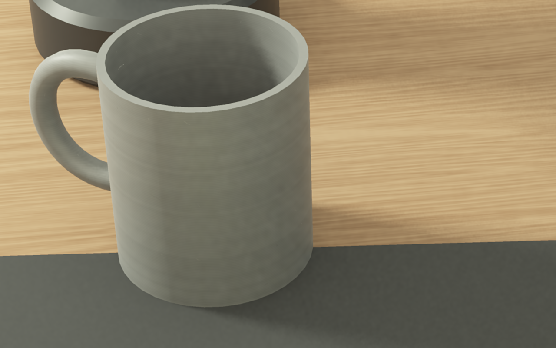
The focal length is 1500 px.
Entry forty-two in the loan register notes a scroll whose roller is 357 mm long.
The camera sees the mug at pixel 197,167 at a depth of 484 mm.
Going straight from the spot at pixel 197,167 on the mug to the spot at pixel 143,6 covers 162 mm.
